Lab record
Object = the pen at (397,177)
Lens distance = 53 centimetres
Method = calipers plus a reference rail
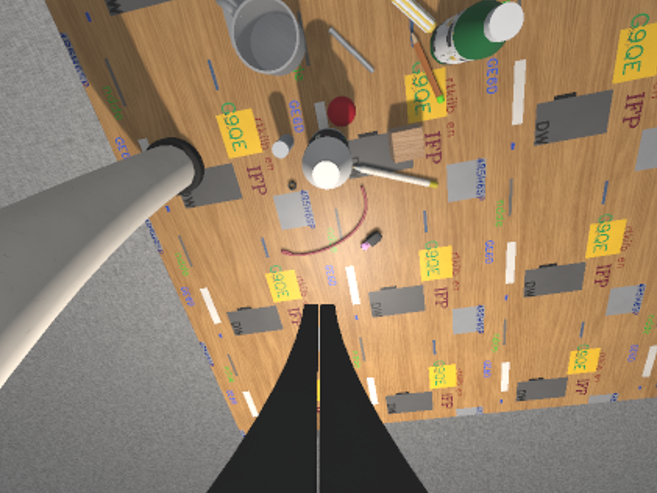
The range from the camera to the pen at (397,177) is 53 centimetres.
